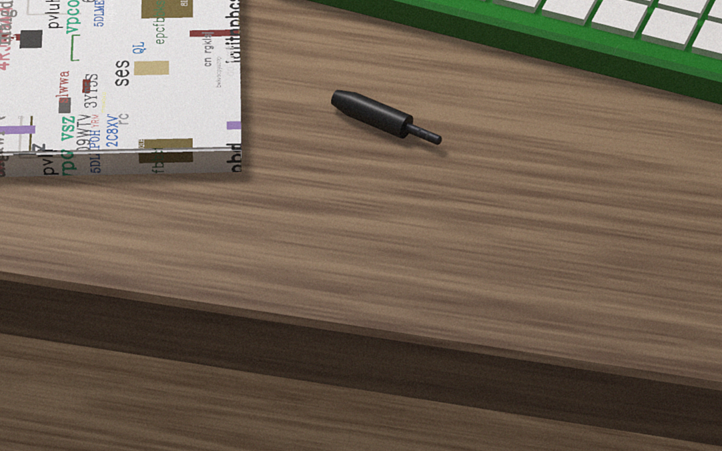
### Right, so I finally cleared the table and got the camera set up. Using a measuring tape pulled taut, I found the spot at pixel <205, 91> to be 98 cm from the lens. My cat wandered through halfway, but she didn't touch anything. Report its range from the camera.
98 cm

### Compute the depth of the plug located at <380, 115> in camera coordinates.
97.6 cm

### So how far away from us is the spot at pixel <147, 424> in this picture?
175.1 cm

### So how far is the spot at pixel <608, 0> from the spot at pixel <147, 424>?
78.7 cm

